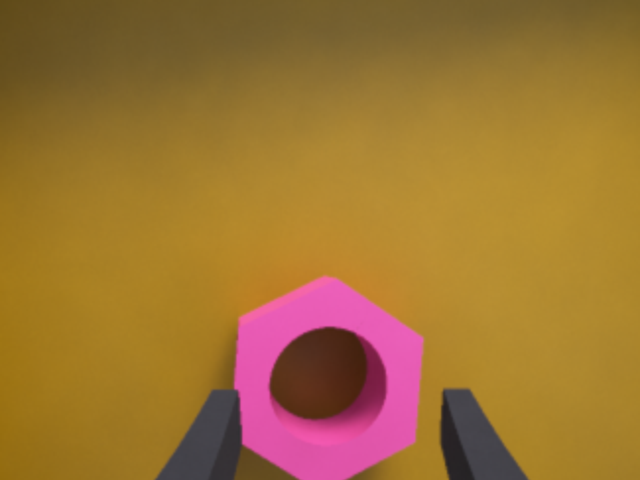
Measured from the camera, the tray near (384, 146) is 149 millimeters away.
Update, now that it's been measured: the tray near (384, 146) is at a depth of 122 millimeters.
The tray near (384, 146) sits 122 millimeters from the camera.
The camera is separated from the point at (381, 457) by 103 millimeters.
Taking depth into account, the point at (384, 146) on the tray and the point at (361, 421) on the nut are 53 millimeters apart.
